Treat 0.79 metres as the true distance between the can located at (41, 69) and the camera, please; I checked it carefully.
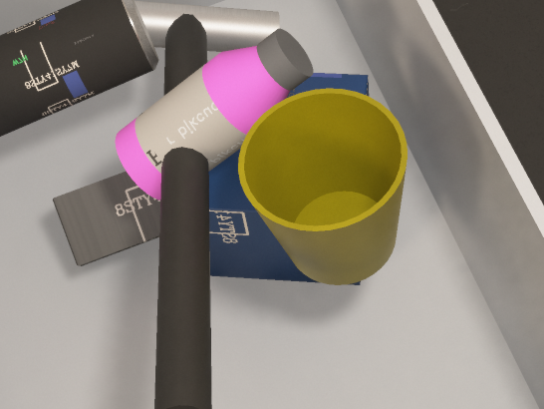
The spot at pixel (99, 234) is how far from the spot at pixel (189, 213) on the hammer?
It comes to 0.137 metres.
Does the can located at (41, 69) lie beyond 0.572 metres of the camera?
yep
